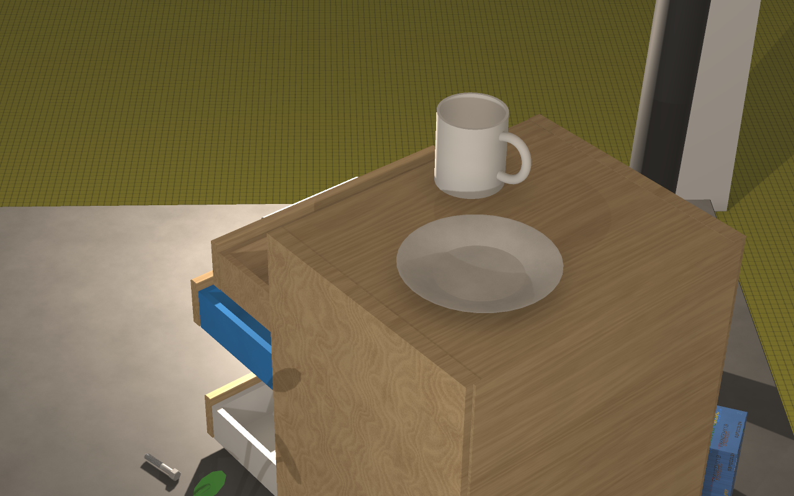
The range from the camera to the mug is 1.64m.
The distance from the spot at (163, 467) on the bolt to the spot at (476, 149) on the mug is 0.61m.
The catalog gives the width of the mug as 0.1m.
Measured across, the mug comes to 0.1m.
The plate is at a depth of 1.62m.
